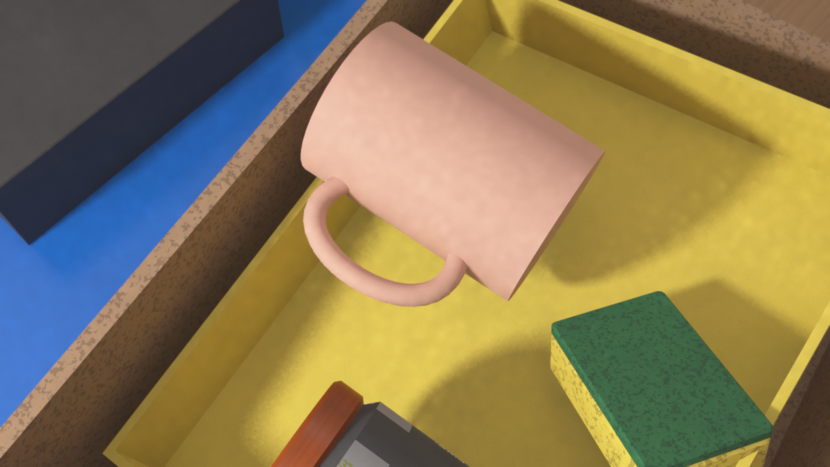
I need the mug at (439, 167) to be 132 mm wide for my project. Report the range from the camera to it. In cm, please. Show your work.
Actual size ≈ 11.5 cm
Edges: (311, 117), (539, 256)
Size in the image = √((539 - 311)² + (256 - 117)²) = 267 px
Focal length ≈ 930 px
Depth = focal length × actual size / size in the image = 930 × 11.5 / 267 = 40.1 cm
